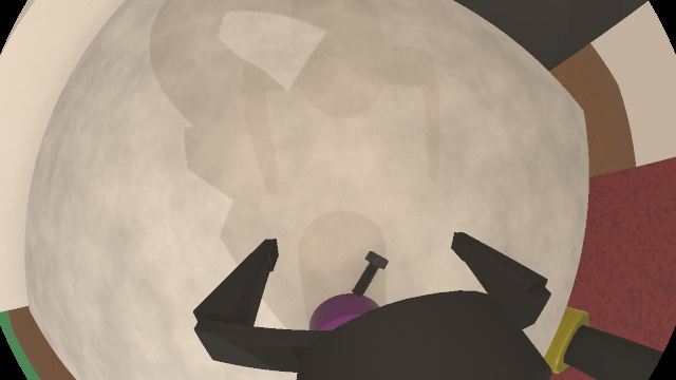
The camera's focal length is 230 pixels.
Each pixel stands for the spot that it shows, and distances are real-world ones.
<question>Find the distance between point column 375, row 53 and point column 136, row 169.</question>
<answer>About 21.5 cm</answer>
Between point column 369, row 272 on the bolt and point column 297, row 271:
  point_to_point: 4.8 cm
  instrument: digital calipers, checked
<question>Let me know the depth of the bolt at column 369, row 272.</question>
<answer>About 13.9 cm</answer>
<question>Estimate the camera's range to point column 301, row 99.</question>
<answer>About 16 cm</answer>
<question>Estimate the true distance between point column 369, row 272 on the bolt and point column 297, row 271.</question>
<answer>4.8 cm</answer>
